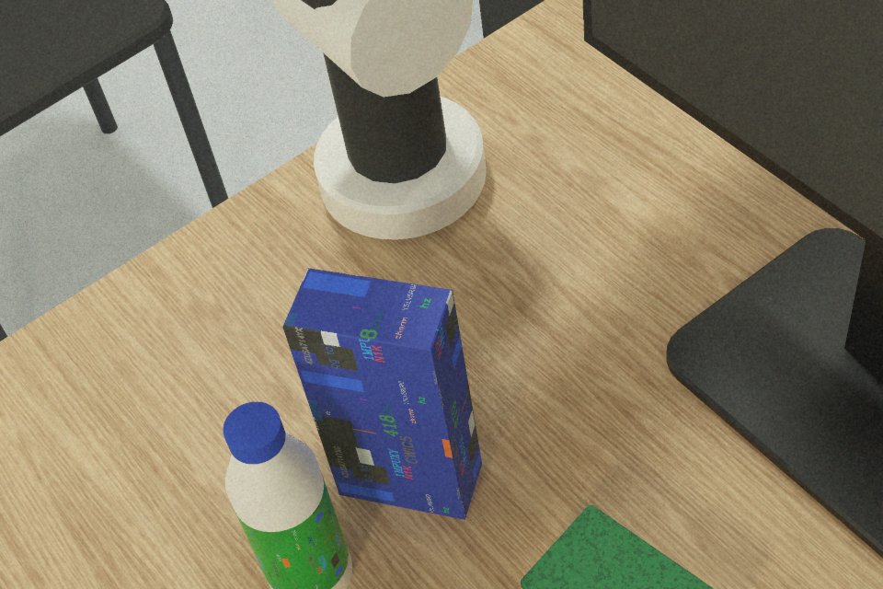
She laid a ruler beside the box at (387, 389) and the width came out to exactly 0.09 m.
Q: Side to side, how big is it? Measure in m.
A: 0.09 m
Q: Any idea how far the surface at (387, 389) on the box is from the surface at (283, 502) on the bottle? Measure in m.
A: approximately 0.08 m
